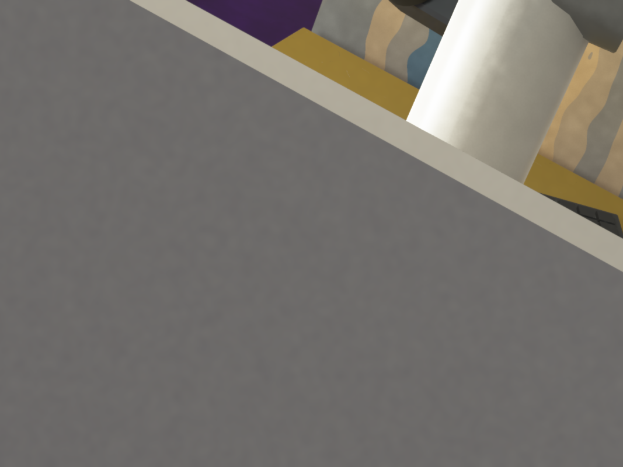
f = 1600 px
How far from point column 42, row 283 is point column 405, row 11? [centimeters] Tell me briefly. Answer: Straight line: 44.5 cm.
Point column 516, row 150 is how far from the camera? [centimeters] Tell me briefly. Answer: 71 cm, roughly.
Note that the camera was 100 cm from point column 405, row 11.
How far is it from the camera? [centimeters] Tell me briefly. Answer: Based on your figure, 100 cm.
